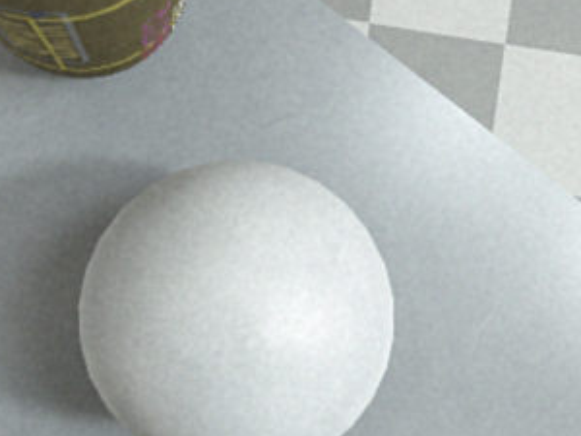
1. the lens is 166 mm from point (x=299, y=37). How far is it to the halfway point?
83 mm
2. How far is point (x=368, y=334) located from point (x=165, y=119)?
72 mm
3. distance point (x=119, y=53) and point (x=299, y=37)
46 mm
